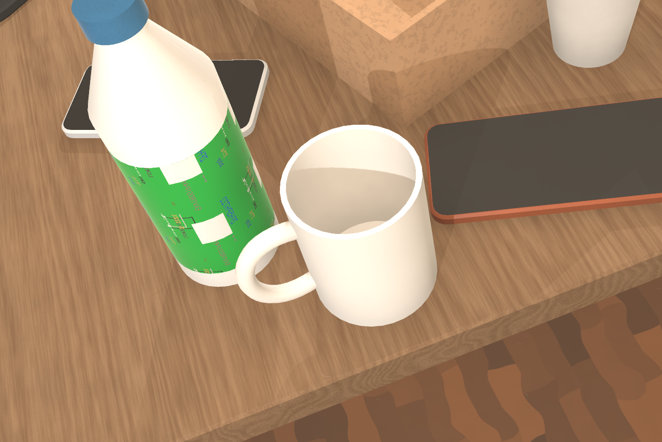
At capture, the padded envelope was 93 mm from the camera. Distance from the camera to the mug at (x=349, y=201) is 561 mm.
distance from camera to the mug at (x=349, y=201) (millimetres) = 561
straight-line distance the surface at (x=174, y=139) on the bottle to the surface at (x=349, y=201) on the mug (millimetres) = 144
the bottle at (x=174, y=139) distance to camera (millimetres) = 460
